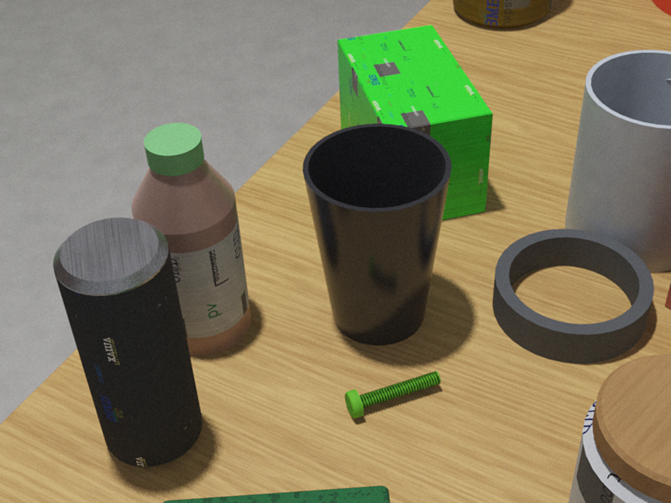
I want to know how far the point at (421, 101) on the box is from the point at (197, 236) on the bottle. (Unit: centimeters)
Approximately 19 centimetres

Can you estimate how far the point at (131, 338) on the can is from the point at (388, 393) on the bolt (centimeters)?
Approximately 15.6 centimetres

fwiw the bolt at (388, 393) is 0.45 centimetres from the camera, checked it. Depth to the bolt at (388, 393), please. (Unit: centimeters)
0.45 centimetres can't be right. It looks like about 54.8 centimetres.

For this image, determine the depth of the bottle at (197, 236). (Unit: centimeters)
Approximately 53 centimetres

